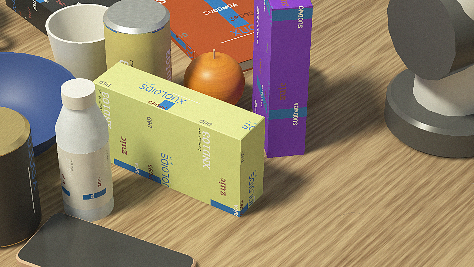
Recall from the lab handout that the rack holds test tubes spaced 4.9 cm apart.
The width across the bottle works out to 4.6 cm.
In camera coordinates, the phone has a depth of 98.9 cm.
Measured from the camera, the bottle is 98 cm away.
